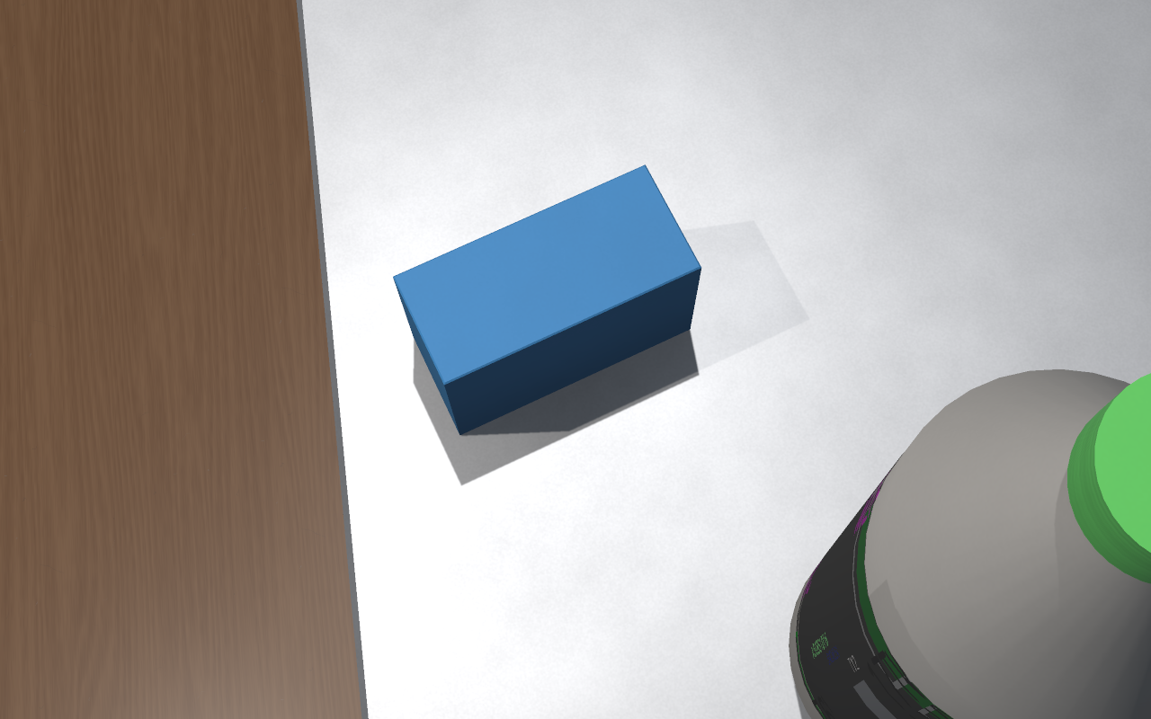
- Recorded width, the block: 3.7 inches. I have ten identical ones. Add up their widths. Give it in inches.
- 37 inches
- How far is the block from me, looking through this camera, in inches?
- 19.2 inches
